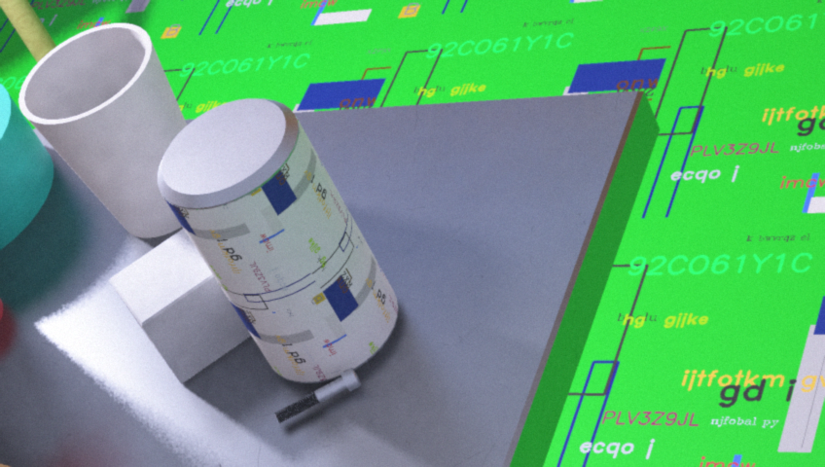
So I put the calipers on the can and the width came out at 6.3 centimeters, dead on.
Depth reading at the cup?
98.5 centimeters

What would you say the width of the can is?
6.3 centimeters

